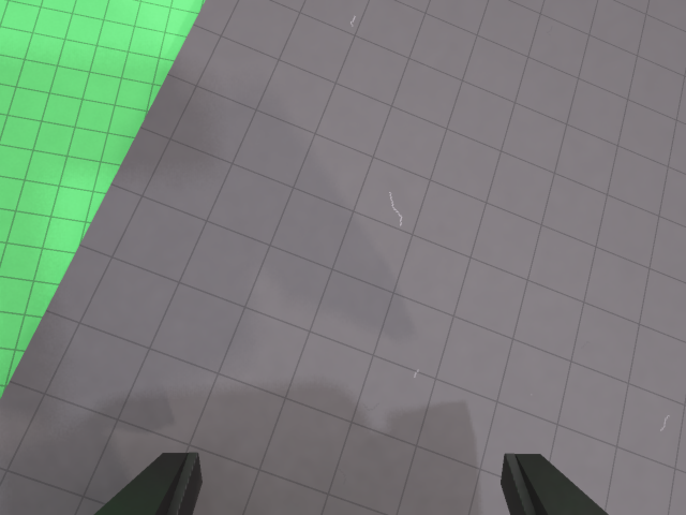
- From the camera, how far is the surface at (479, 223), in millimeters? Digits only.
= 175
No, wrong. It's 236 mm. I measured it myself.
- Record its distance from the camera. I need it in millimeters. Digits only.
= 236
